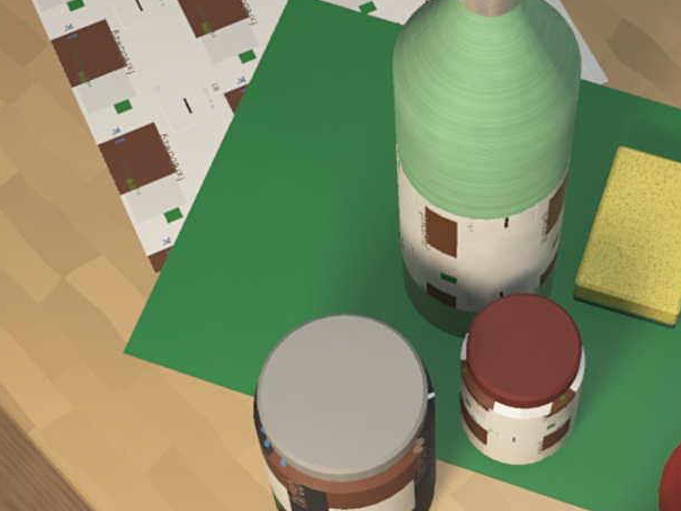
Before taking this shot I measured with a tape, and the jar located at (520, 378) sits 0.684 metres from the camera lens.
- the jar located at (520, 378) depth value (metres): 0.684
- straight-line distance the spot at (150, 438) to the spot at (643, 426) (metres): 0.203
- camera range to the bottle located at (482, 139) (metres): 0.613
